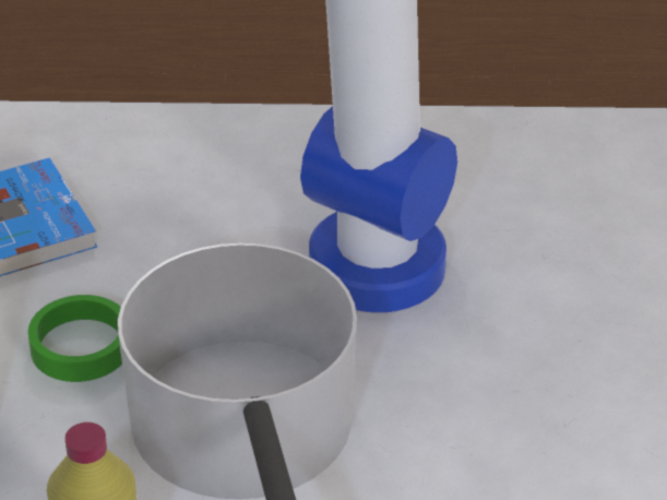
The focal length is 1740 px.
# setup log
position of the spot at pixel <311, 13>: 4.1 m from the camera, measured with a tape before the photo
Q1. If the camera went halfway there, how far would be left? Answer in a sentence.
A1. Going by the figure you gave, it's 2.05 m.

